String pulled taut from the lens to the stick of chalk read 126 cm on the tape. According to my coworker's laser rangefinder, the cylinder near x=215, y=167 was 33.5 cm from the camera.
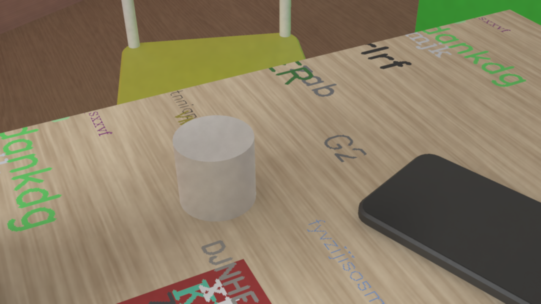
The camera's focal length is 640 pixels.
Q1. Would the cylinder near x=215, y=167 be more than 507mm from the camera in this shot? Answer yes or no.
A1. No

